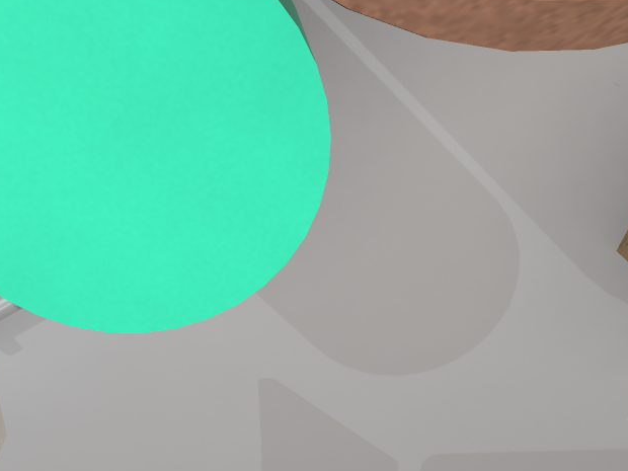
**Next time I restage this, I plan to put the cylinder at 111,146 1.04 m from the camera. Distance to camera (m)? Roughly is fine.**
Roughly 0.09 m.

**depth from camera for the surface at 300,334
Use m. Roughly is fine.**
The depth is 0.19 m.

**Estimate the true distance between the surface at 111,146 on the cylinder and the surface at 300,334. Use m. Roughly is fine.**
Straight line: 0.1 m.

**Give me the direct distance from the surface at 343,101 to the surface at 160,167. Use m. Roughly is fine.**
Approximately 0.08 m.

